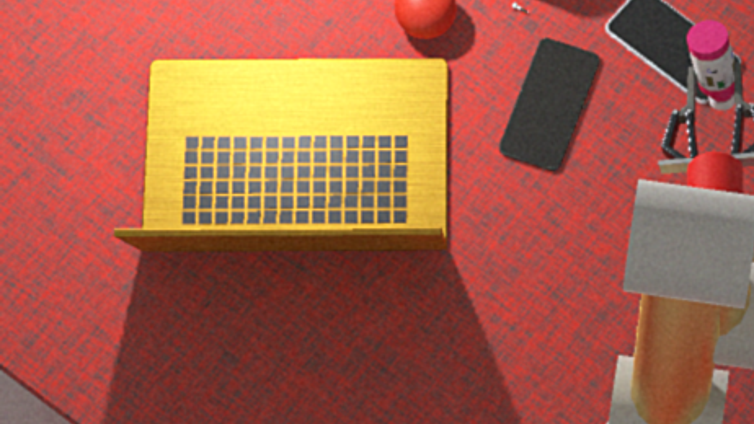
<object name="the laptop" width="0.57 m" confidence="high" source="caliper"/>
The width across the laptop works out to 0.57 m.
